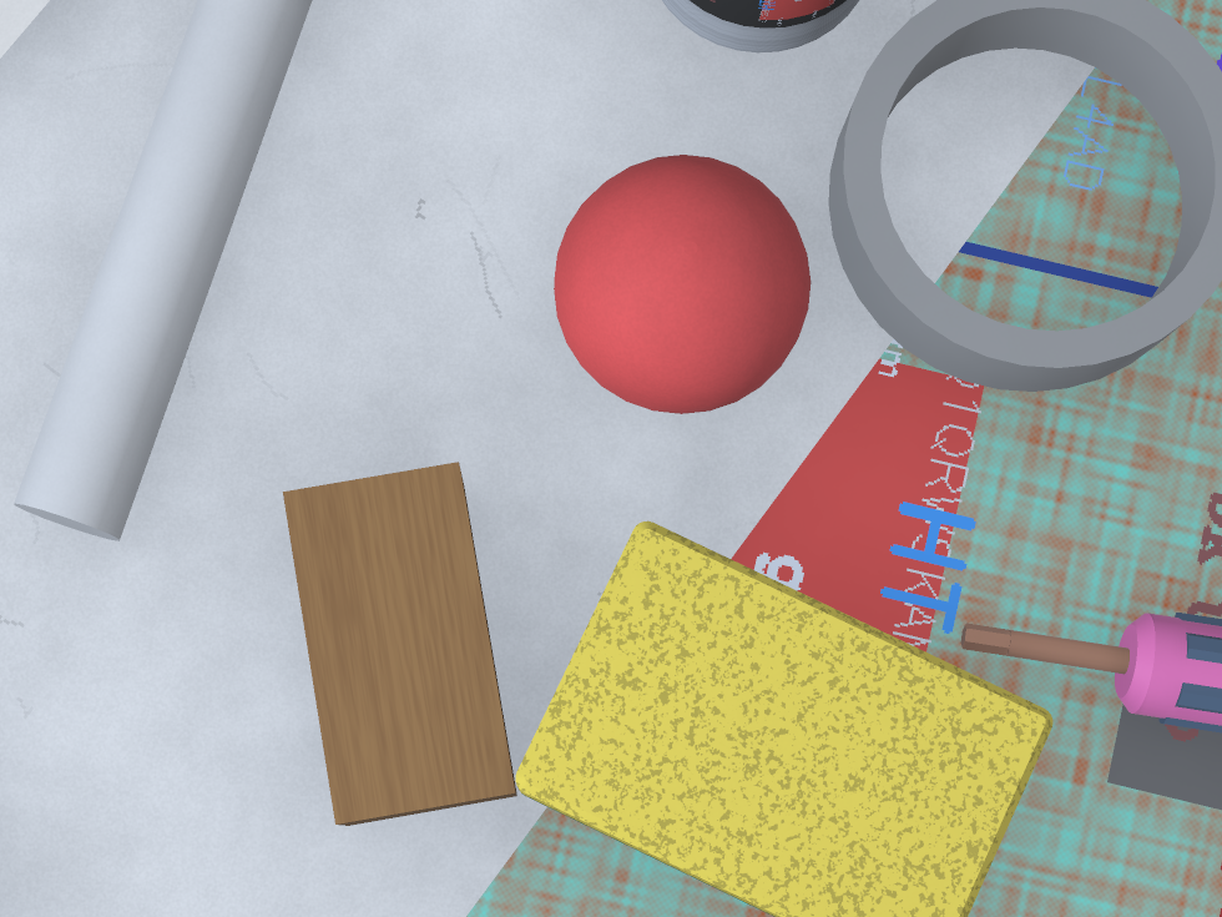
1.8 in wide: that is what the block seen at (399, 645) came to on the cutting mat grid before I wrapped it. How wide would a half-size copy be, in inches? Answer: 0.9
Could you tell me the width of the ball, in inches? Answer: 2.5
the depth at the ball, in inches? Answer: 19.5
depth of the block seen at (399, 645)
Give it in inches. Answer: 20.2
